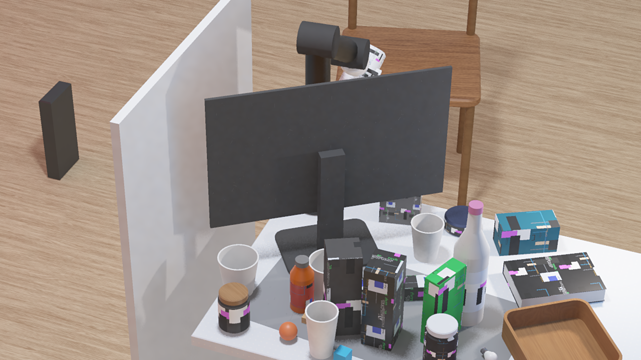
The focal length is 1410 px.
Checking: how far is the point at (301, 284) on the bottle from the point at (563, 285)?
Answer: about 1.9 ft
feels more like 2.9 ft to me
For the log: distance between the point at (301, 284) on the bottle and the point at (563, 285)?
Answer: about 1.9 ft
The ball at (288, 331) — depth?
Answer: about 9.8 ft
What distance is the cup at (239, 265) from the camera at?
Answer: about 10.3 ft
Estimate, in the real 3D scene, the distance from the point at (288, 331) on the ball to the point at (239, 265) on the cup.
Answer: about 0.8 ft
